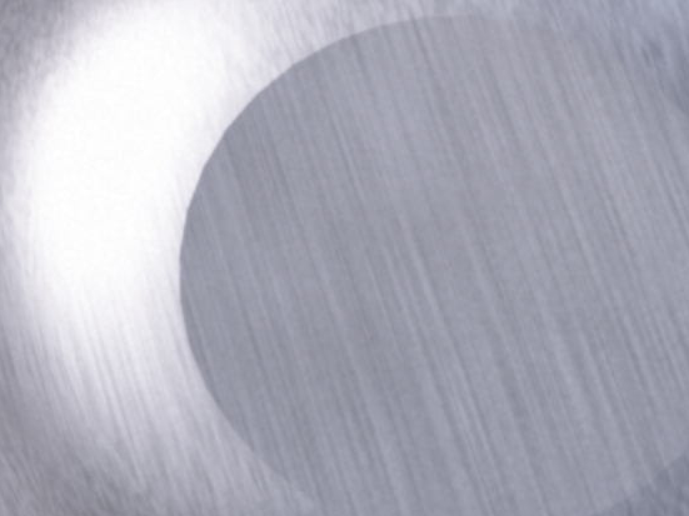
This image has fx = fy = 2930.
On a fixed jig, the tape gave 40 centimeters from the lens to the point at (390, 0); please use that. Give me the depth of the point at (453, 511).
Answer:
37.2 centimeters.
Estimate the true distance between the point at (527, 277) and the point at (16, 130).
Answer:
7 centimeters.
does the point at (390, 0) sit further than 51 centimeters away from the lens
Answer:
No.
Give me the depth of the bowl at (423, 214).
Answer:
38.8 centimeters.
